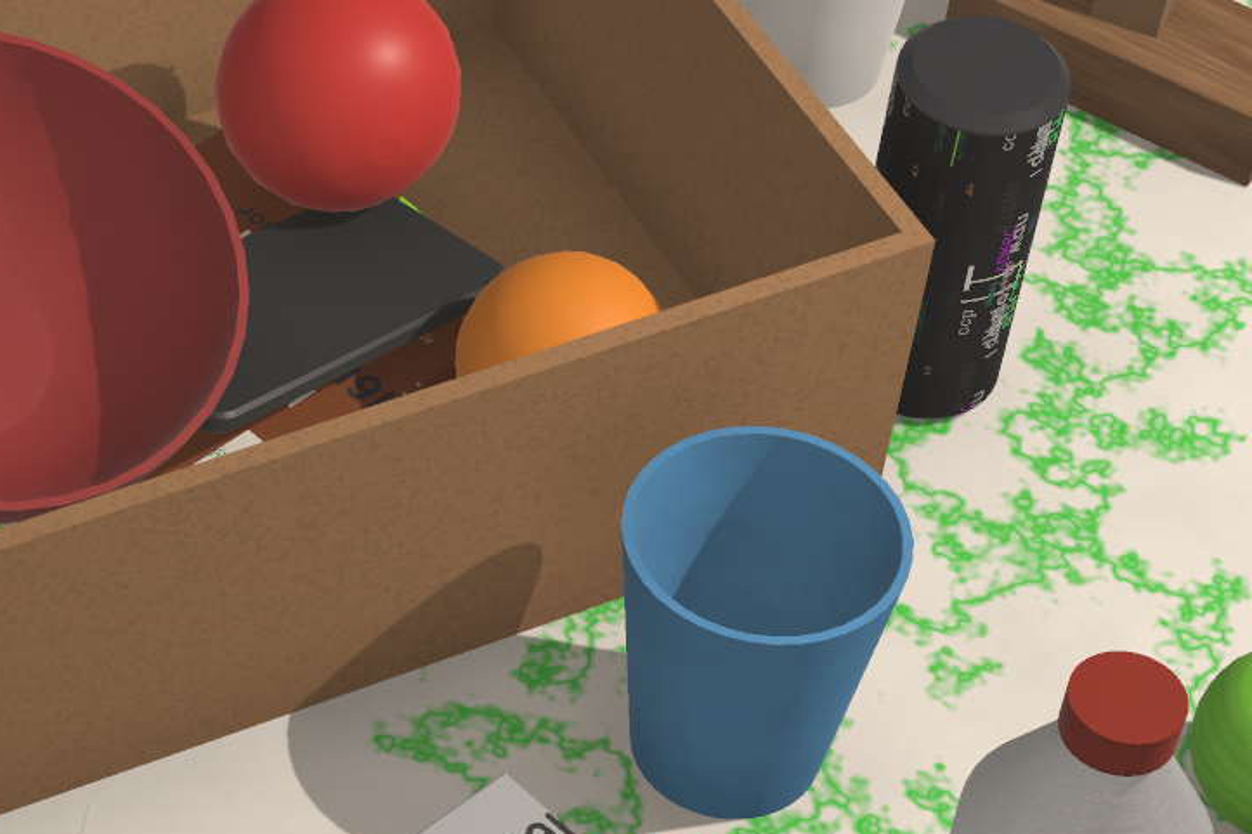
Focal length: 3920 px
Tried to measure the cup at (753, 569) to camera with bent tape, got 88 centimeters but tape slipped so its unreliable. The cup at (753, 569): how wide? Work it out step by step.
Depth: about 111.6 cm
Endpoints: (623, 563), (863, 674)
Size in the image = sqrt((863 - 623)^2 + (674 - 563)^2) = 264 px
Physical size = depth * size in the image / focal length = 111.6 * 264 / 3920 = 7.5 cm
